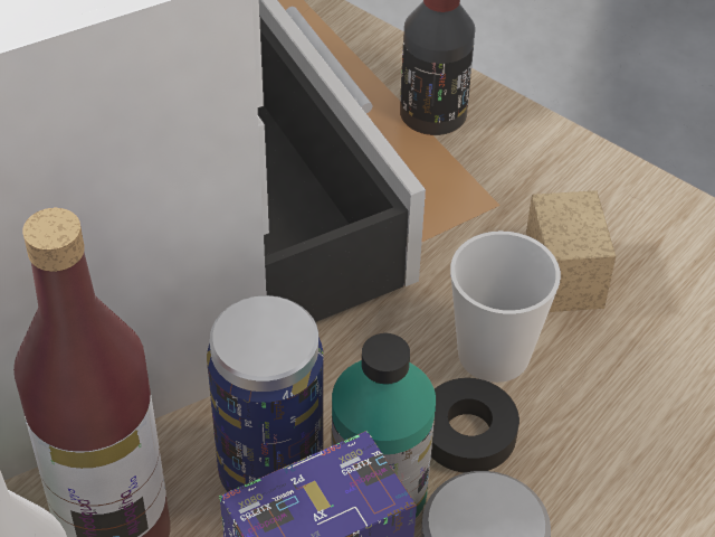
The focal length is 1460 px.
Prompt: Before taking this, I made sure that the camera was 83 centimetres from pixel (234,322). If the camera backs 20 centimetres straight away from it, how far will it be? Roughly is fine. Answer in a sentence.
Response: That would be 103 centimetres.

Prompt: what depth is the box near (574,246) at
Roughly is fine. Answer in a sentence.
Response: The range from the camera to the box near (574,246) is 98 centimetres.

